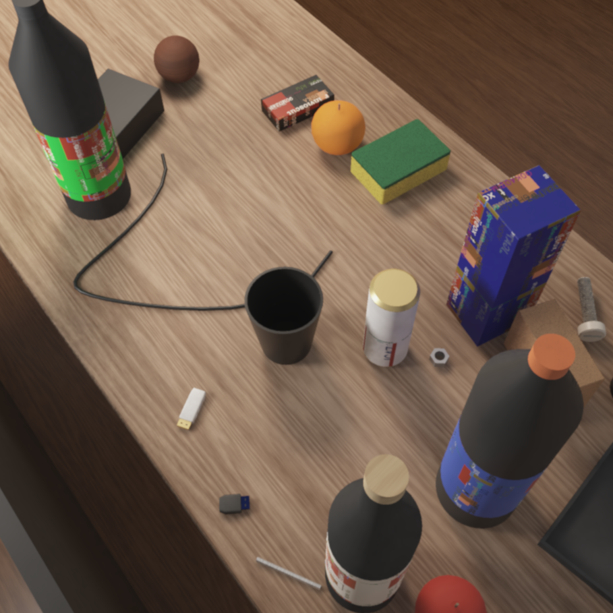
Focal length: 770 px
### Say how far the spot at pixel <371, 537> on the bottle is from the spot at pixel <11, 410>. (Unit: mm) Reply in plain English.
approx 1104 mm

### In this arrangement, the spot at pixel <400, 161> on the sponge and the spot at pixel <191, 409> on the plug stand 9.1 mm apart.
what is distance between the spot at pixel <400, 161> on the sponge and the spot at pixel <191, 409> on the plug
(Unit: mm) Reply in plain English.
Roughly 424 mm. The 9.1 mm figure must have the wrong number or unit.

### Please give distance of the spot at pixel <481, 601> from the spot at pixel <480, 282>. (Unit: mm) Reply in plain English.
Estimated: 324 mm.

